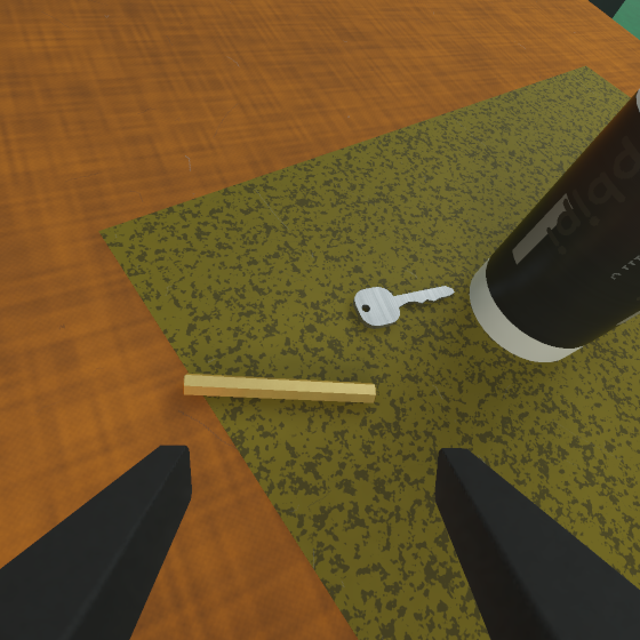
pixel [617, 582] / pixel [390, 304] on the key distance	5.2 inches
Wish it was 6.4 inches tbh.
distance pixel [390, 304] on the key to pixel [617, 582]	5.2 inches
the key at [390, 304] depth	7.2 inches
